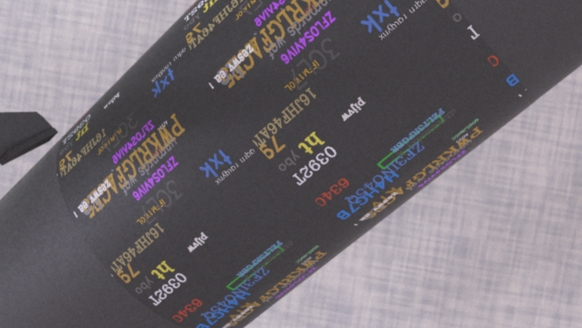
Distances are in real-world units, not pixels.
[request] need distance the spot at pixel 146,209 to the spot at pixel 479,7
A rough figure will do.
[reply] Approximately 0.1 m
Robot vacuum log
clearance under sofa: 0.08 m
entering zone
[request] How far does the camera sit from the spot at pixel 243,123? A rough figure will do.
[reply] Approximately 0.17 m
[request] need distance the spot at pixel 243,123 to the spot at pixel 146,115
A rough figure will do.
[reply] Approximately 0.03 m
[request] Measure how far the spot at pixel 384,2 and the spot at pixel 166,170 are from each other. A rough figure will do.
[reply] Approximately 0.07 m
